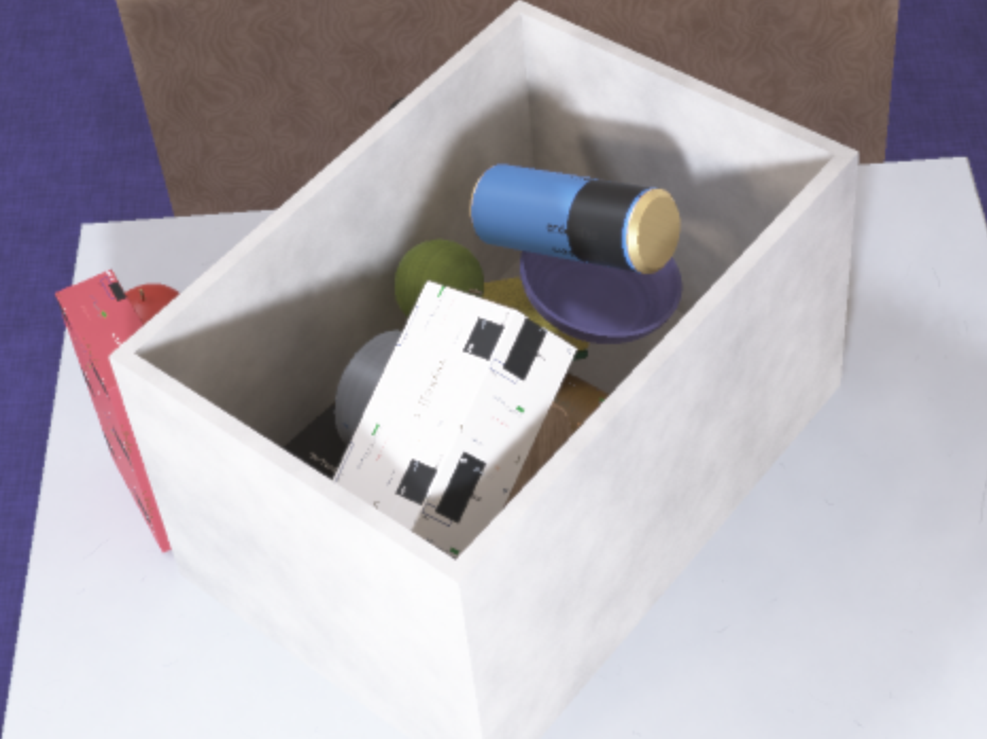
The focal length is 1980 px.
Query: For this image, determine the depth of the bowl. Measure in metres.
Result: 1.312 meters
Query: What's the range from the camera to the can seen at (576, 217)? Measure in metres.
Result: 1.223 meters
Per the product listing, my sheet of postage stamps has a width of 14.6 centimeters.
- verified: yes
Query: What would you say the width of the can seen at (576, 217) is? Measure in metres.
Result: 0.05 meters
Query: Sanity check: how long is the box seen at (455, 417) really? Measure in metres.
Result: 0.13 meters
